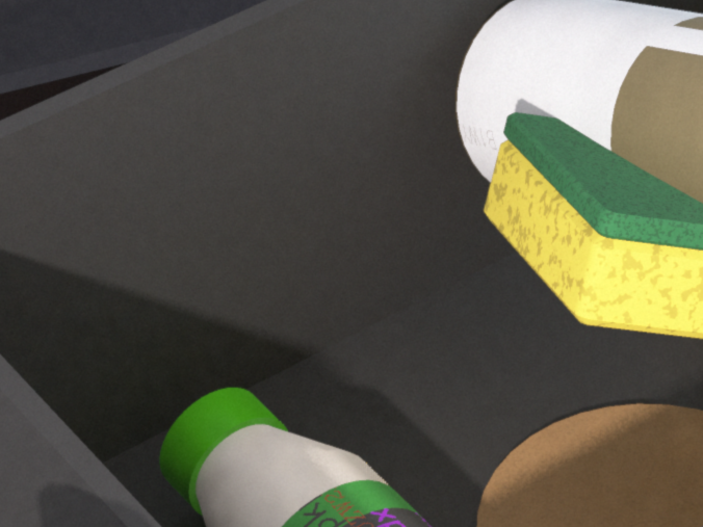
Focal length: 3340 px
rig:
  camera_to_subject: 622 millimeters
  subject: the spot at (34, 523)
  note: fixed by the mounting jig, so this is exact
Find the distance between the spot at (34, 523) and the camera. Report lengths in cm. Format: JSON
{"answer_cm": 62.2}
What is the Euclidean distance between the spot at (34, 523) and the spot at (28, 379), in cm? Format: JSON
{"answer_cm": 8.5}
